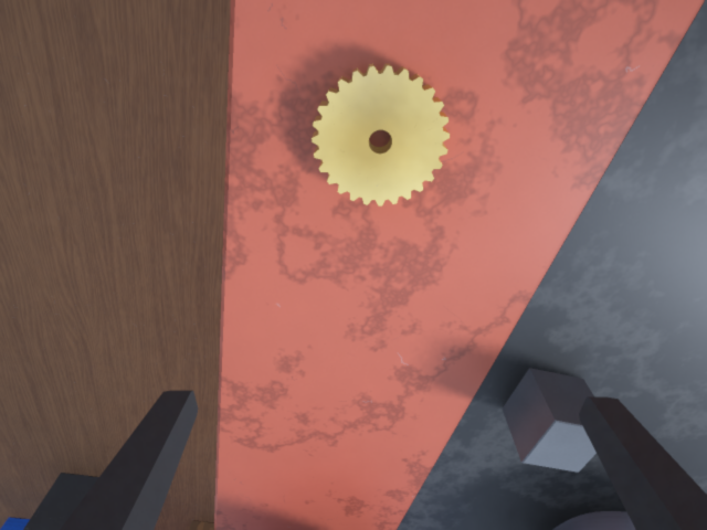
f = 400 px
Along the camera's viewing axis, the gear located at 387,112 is 134 millimetres out.
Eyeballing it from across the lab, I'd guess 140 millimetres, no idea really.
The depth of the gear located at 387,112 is 134 millimetres.
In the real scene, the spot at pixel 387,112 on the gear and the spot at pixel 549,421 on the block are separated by 152 millimetres, point to point.
